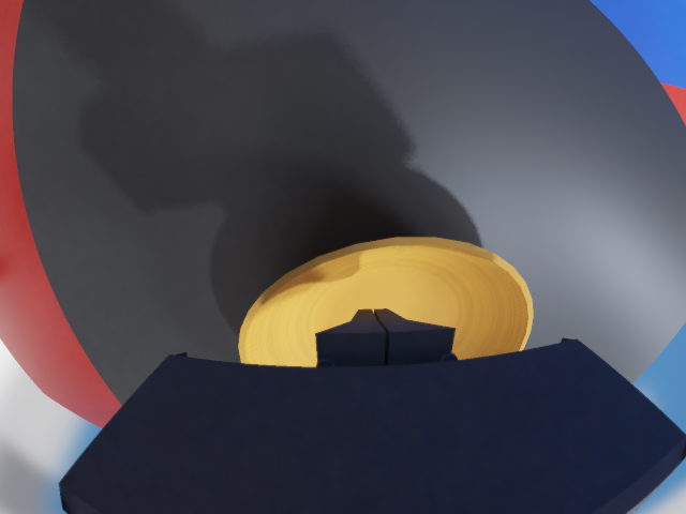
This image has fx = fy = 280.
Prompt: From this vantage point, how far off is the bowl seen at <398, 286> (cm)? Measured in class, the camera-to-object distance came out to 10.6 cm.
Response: It's 10.6 centimetres away.

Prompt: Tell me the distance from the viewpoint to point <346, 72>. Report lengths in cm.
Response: It's 6.8 centimetres away.

